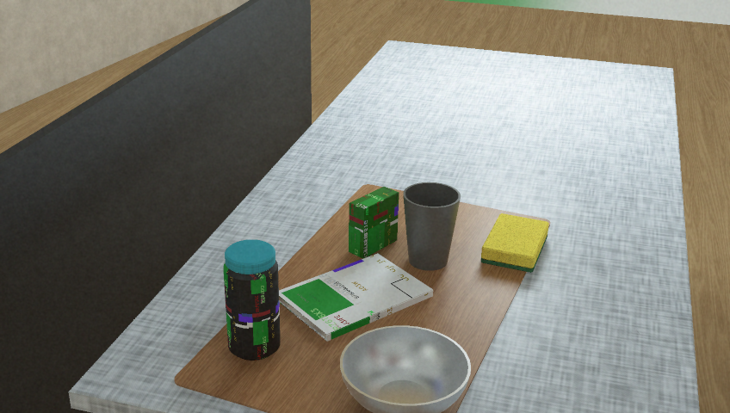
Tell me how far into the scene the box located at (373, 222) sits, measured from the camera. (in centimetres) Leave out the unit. 126
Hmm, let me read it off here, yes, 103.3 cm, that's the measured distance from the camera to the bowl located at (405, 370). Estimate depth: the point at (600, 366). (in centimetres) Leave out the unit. 106.2
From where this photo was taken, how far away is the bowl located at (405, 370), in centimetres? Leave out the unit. 103.3
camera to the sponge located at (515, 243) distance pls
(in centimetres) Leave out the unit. 126.8
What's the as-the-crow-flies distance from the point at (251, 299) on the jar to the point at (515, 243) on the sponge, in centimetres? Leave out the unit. 43
